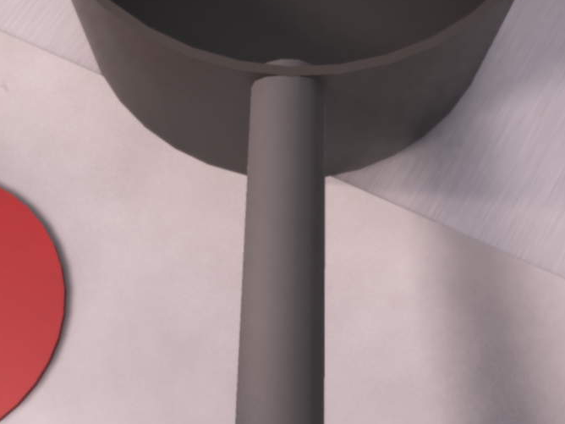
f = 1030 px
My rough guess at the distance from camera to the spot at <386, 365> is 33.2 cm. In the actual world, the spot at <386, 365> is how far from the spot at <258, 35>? 13.5 cm
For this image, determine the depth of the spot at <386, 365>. 36.3 cm
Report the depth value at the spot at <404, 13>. 40.2 cm
